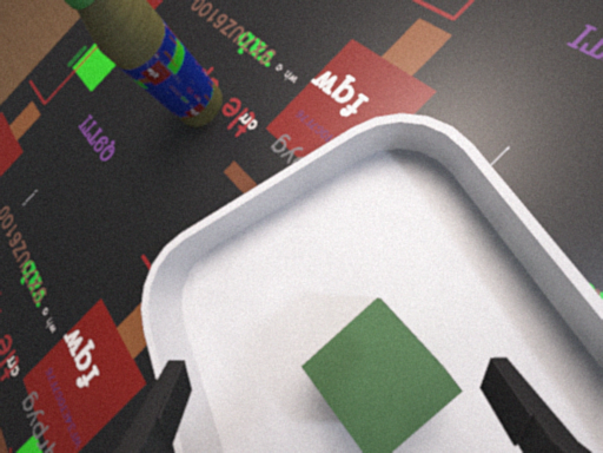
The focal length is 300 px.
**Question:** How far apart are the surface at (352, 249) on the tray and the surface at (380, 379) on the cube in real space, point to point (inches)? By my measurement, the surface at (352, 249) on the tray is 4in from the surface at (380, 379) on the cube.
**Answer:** 4

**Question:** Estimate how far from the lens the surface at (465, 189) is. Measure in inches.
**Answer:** 9

